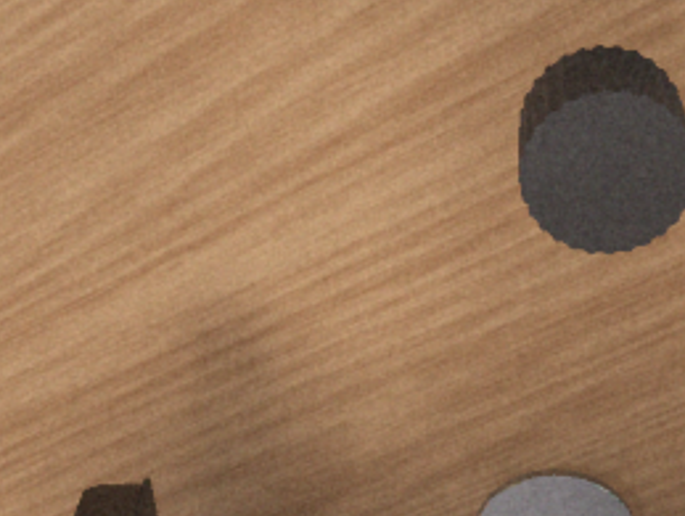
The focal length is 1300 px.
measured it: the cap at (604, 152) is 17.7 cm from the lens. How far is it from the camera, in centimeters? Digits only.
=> 17.7
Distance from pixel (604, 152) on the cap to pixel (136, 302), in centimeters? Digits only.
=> 8.5
